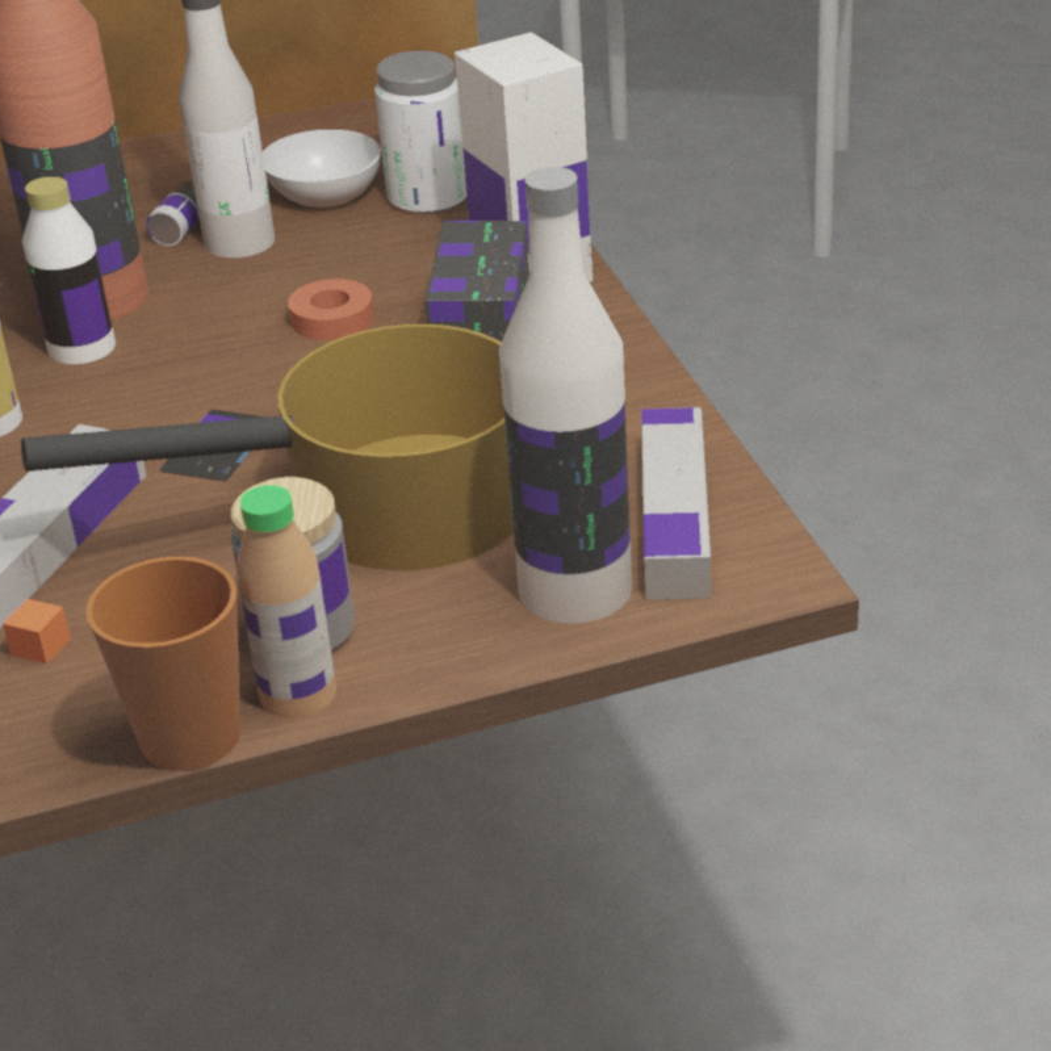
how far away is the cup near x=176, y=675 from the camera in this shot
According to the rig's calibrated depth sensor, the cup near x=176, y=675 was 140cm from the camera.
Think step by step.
Depth = 140.0 cm (given)
No estimate is needed, so the answer is 140.0 cm.
